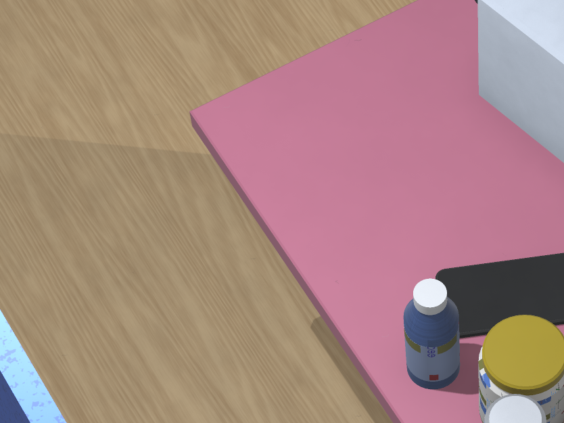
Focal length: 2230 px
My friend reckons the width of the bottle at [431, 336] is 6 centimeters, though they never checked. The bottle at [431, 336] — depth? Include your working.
Real size ≈ 4.9 cm
Opposite edges: (404, 334), (459, 333)
Apparent size = sqrt((459 - 404)^2 + (334 - 333)^2) = 55 px
Depth = focal length * real size / apparent size = 2230 * 4.9 / 55 = 198.7 cm
